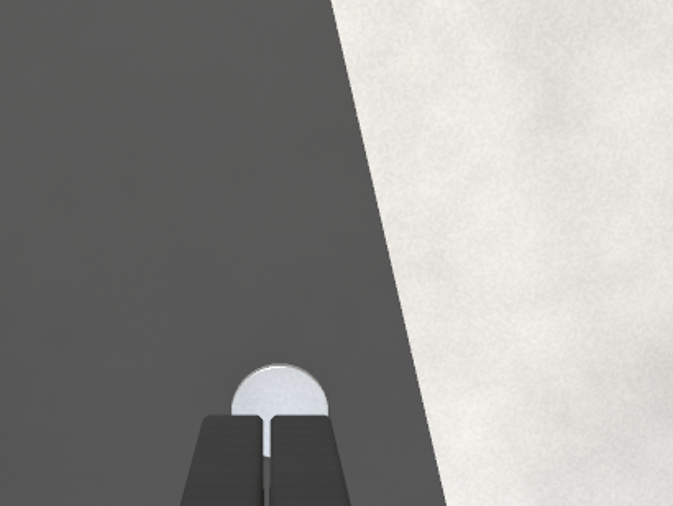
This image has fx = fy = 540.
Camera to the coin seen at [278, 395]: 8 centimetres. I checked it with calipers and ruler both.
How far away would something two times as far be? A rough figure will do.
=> 16 centimetres
